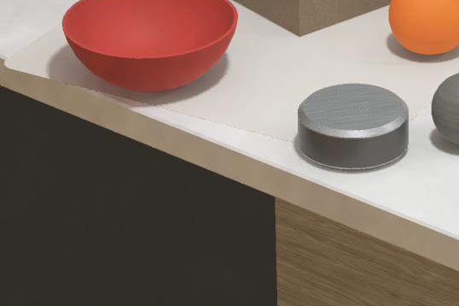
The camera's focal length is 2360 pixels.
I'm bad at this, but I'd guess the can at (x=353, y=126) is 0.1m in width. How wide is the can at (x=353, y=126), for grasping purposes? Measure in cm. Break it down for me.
Depth: about 178.6 cm
Opposite edges: (298, 127), (408, 127)
Size in pixels = 408 - 298 = 110 px
Real size = depth * size in pixels / focal length = 178.6 * 110 / 2360 = 8.3 cm
